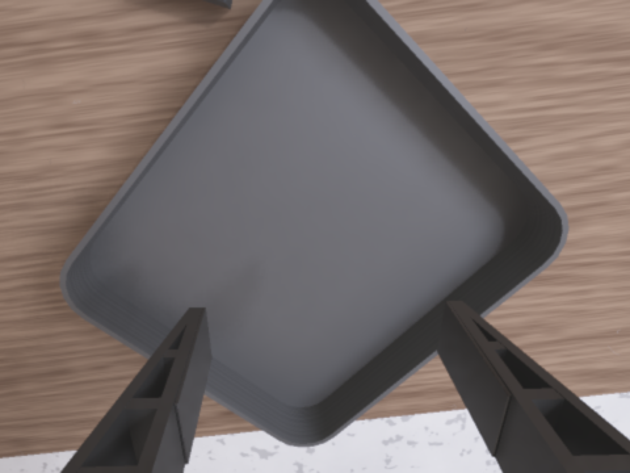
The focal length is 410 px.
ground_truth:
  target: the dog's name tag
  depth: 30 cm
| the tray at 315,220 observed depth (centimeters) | 23 |
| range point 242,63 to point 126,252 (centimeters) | 12 |
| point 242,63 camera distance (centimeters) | 19 |
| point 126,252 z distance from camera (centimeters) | 22 |
